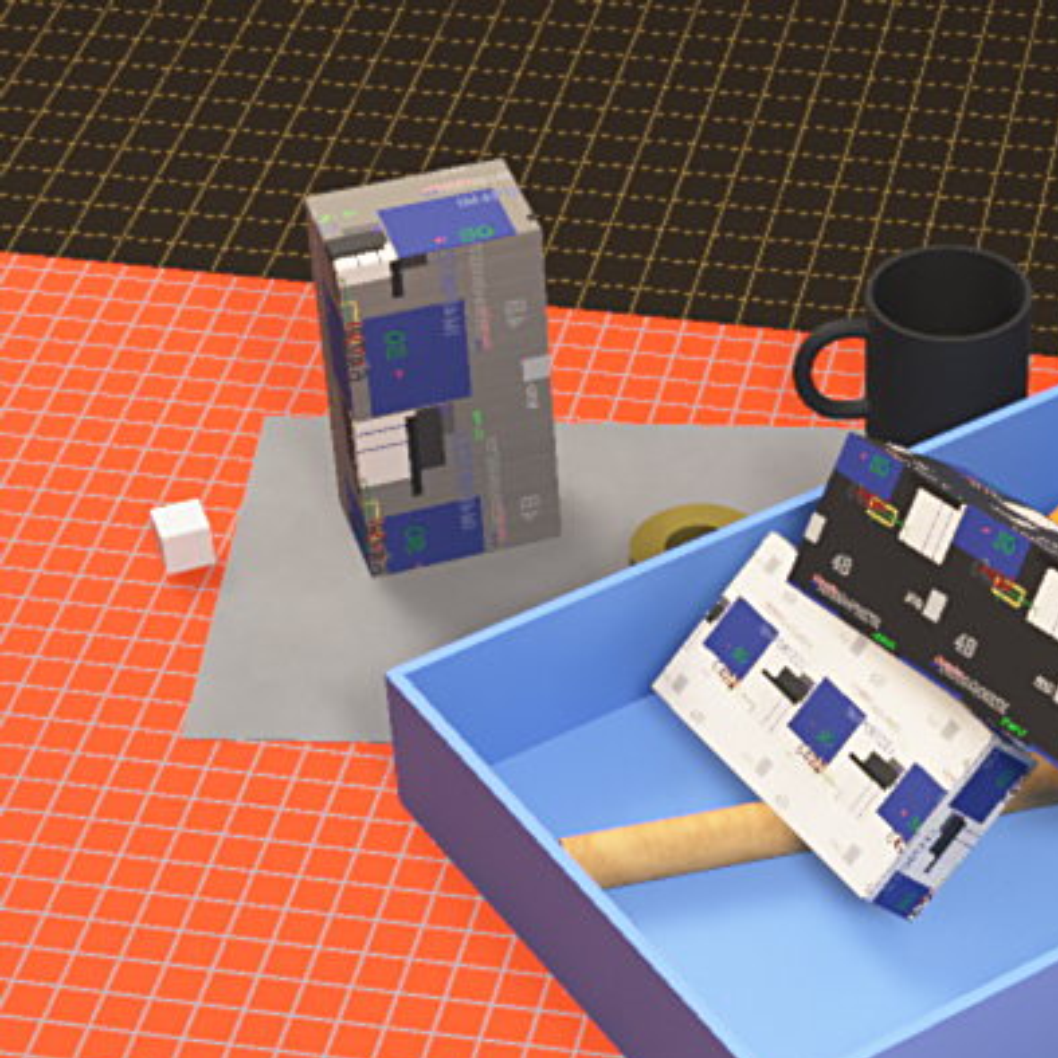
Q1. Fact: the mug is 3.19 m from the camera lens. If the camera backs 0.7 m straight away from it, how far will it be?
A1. 3.89 m.

